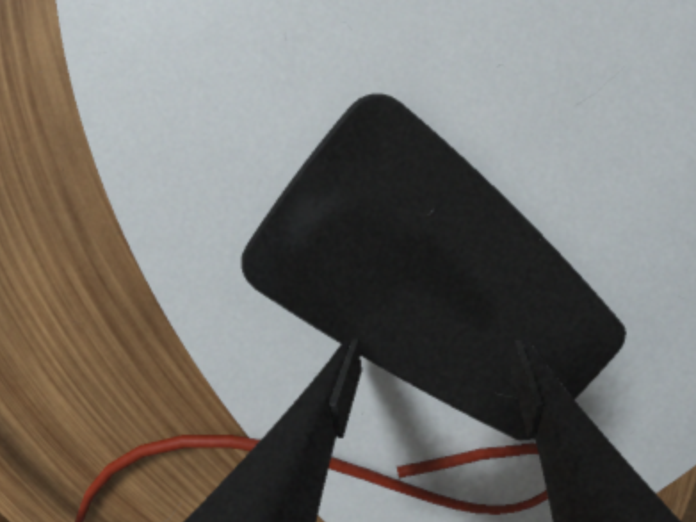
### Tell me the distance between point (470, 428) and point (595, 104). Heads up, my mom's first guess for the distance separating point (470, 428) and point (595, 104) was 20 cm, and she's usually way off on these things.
14.8 cm

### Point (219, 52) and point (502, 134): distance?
9.7 cm

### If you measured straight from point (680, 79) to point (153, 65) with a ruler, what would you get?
20.4 cm

